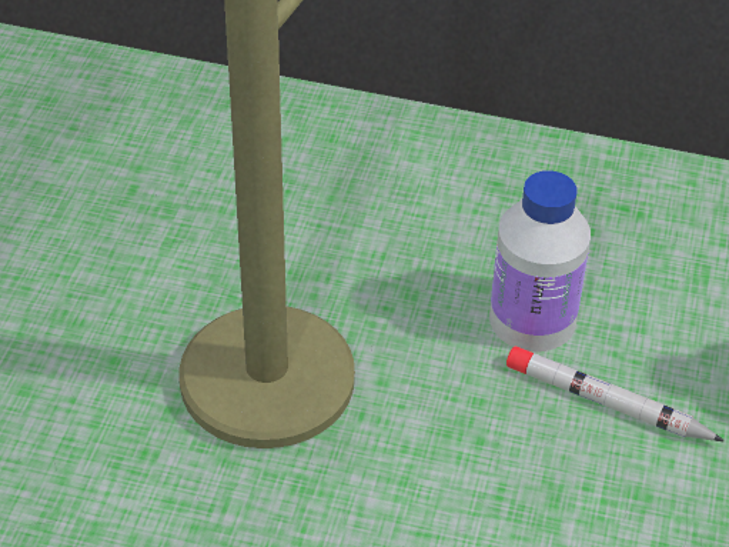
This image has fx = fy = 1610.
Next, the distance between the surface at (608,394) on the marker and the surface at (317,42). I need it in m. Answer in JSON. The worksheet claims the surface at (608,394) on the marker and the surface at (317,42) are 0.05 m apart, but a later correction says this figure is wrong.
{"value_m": 0.62}
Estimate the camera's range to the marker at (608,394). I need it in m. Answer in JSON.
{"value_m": 0.93}
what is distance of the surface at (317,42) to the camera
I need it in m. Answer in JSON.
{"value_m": 1.45}
